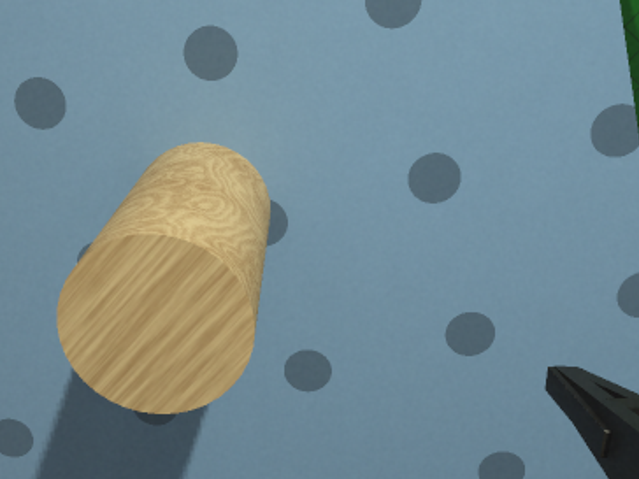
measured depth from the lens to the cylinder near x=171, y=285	147 mm
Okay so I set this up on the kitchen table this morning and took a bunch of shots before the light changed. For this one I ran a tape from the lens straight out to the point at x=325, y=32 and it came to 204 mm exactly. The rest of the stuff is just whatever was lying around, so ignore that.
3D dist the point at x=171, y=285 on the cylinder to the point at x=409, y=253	96 mm
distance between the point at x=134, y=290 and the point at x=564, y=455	162 mm
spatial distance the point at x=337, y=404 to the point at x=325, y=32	113 mm
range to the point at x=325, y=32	204 mm
